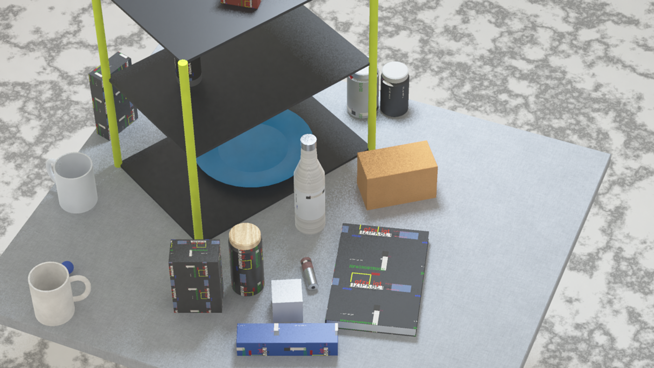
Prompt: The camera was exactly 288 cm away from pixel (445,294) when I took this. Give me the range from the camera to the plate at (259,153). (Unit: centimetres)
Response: 312

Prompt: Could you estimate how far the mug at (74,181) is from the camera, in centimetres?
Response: 297

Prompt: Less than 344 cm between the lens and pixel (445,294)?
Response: Yes

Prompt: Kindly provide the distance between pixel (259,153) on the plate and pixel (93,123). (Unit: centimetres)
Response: 113

